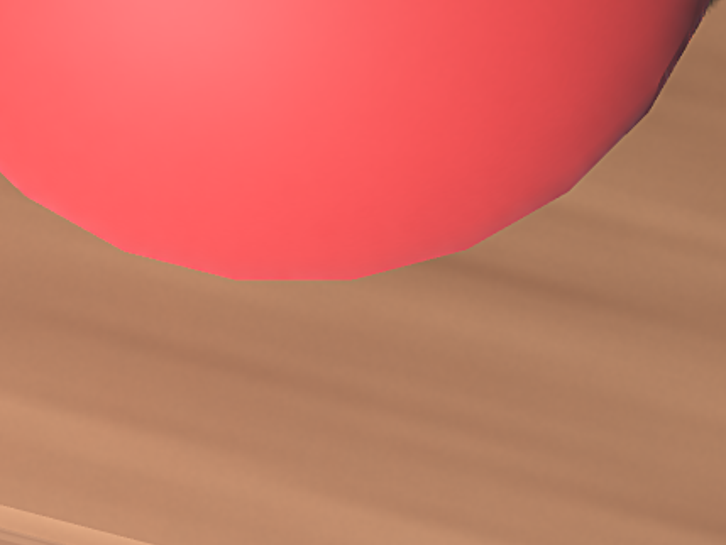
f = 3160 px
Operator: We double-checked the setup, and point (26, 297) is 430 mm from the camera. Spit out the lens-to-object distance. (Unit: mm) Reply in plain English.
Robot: The depth of point (26, 297) is 430 mm.
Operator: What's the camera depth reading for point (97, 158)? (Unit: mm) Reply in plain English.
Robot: Along the camera's viewing axis, point (97, 158) is 362 mm out.
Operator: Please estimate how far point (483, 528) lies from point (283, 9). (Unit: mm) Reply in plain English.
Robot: A straight line from point (483, 528) to point (283, 9) would be 104 mm long.
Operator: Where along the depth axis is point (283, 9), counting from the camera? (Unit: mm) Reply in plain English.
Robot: The scene depth at point (283, 9) is 344 mm.
